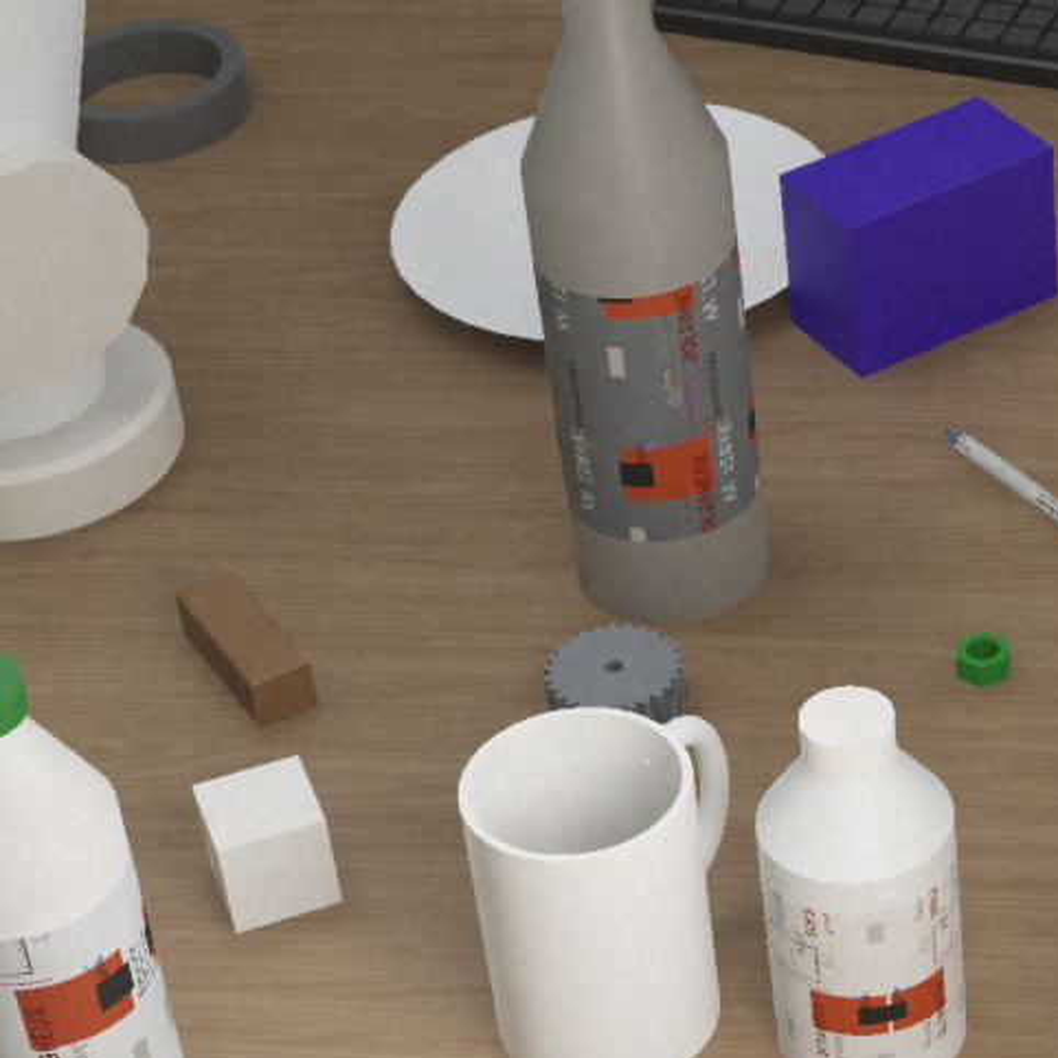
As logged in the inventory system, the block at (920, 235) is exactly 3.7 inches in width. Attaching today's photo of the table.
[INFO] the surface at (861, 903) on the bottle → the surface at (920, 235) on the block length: 13.5 inches
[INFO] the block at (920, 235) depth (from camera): 45.2 inches
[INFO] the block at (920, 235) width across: 3.7 inches
